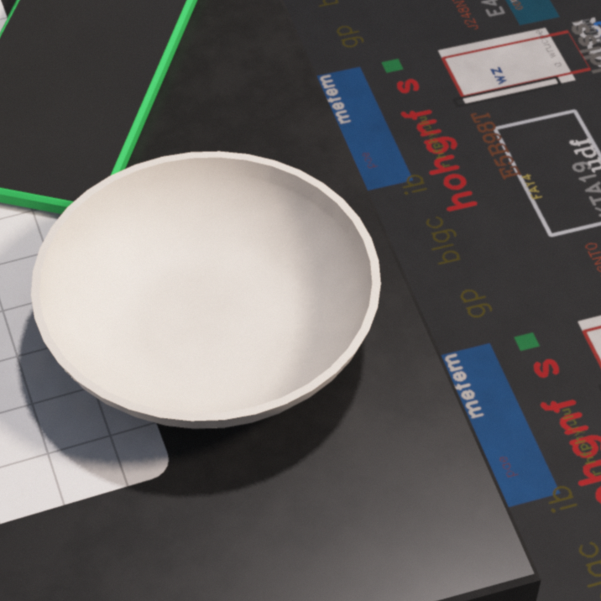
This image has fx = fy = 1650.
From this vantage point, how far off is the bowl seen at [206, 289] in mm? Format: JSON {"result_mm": 636}
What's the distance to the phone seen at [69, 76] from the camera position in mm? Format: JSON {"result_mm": 703}
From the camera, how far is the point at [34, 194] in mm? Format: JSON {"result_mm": 661}
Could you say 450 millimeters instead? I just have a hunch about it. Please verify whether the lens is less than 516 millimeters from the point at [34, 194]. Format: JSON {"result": false}
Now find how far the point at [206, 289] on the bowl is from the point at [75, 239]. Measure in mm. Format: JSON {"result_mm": 53}
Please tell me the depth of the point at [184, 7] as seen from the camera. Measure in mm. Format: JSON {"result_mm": 731}
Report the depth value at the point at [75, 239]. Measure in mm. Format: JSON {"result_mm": 627}
